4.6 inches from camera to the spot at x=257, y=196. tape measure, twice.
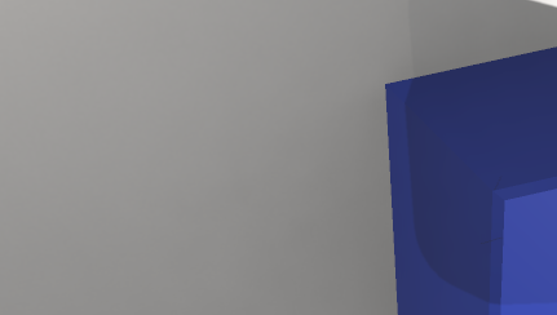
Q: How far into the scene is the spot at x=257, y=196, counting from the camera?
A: The stated value is 4.6 inches.
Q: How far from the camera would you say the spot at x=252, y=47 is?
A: 4.2 inches from the camera.
